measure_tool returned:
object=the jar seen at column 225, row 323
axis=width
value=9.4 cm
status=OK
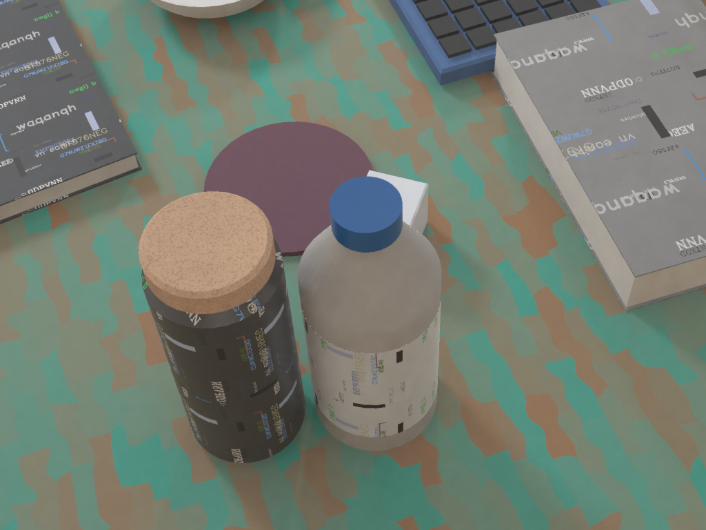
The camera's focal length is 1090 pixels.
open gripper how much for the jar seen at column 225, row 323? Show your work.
True size = 9.4 cm (given)
So the width is 9.4 cm.
